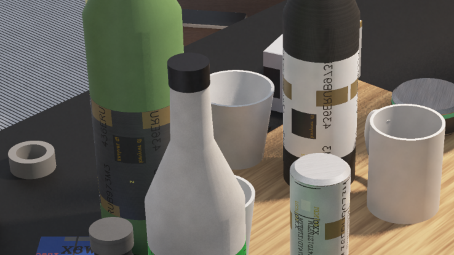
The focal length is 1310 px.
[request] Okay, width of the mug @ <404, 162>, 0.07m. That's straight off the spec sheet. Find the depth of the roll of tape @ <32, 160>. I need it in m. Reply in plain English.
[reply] The roll of tape @ <32, 160> sits 1.33m from the camera.
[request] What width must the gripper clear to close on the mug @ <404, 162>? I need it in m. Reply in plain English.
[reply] The width across the mug @ <404, 162> works out to 0.07m.
